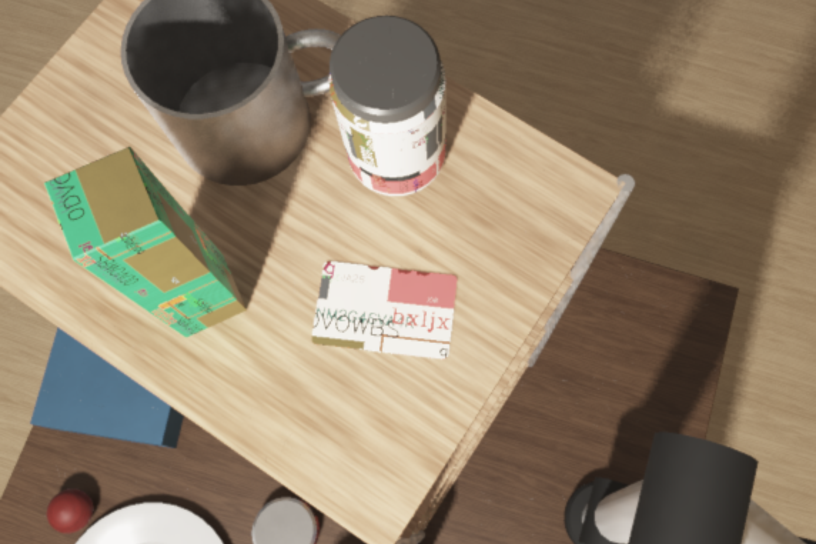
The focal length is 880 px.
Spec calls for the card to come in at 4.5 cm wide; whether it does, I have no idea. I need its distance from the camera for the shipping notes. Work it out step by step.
Physical size ≈ 5.2 cm
Edges: (379, 350), (388, 269)
Size in pixels = sqrt((388 - 379)^2 + (350 - 269)^2) = 81 px
Depth = focal length * physical size / size in pixels = 880 * 5.2 / 81 = 56.5 cm
